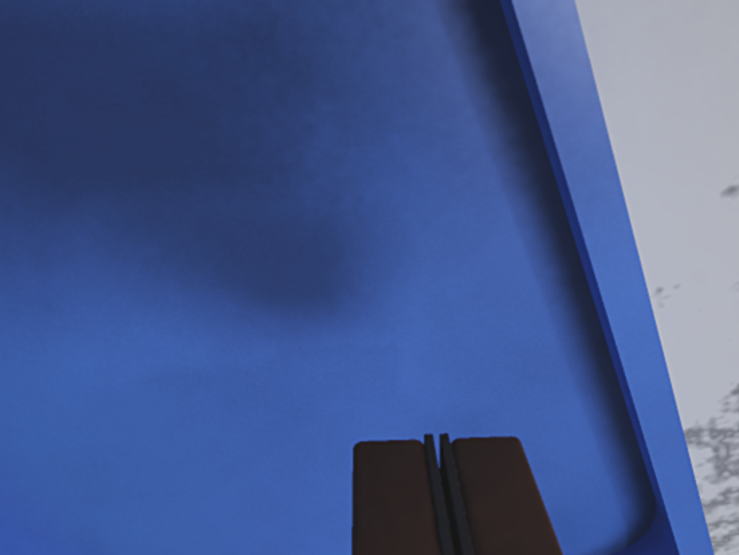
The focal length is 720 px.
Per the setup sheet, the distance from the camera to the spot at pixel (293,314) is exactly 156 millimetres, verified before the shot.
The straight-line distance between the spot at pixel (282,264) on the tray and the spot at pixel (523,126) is 55 millimetres.
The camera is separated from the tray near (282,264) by 148 millimetres.
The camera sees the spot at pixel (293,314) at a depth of 156 millimetres.
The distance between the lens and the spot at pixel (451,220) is 142 millimetres.
